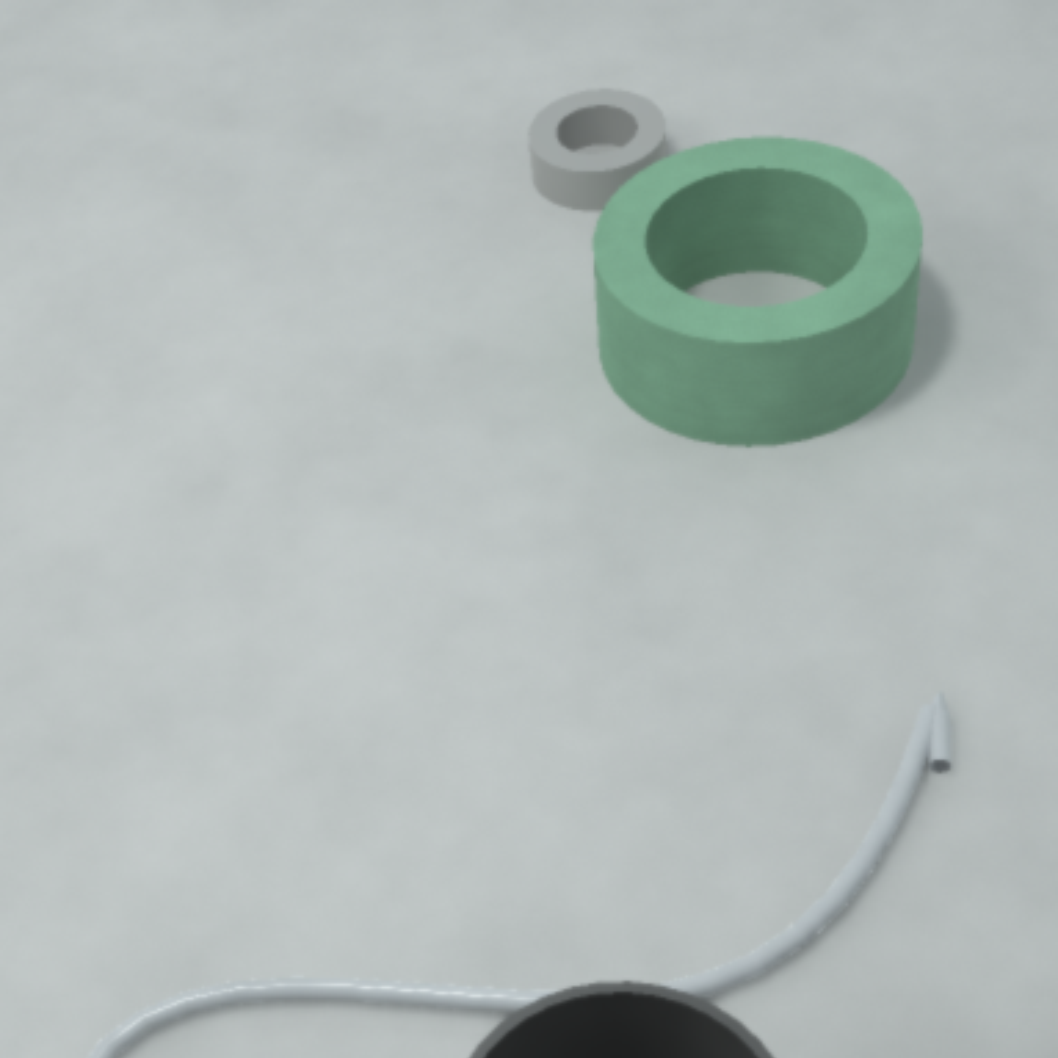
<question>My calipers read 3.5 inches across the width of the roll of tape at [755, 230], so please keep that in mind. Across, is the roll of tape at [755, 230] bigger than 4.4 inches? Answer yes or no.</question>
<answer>no</answer>
